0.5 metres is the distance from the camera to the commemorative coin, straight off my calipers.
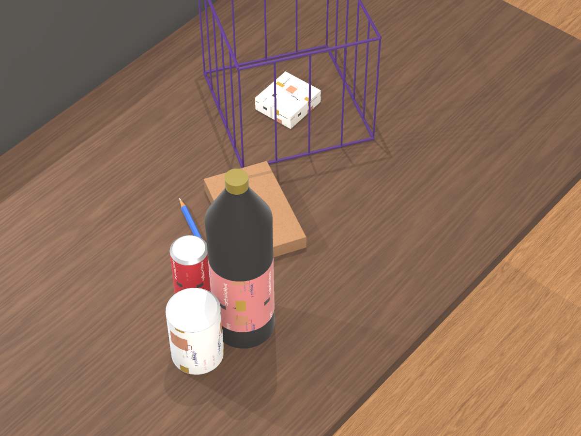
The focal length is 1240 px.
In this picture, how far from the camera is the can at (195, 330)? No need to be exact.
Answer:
1.7 metres
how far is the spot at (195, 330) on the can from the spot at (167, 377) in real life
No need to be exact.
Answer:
0.1 metres
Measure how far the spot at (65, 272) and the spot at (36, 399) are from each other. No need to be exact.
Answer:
0.2 metres
